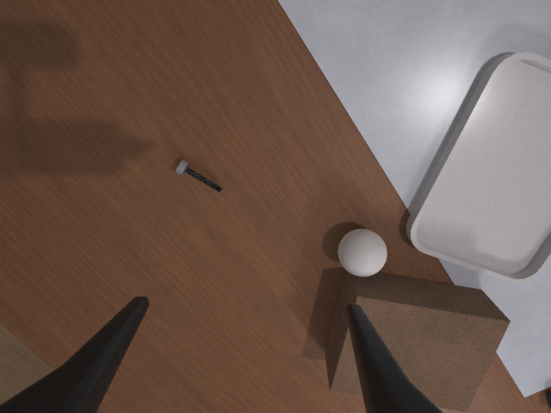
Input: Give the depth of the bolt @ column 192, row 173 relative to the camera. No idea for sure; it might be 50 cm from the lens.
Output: approximately 41.4 cm
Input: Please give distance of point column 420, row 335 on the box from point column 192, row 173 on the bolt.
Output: approximately 32.5 cm
